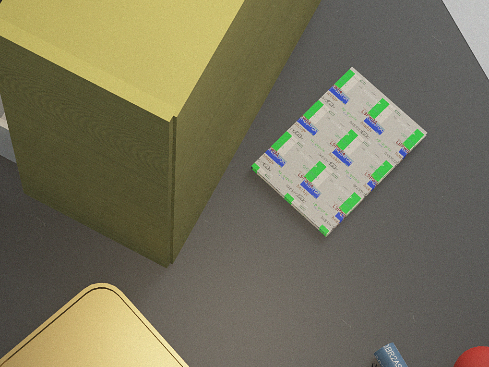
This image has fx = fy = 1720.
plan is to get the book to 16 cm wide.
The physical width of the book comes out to 12 cm.
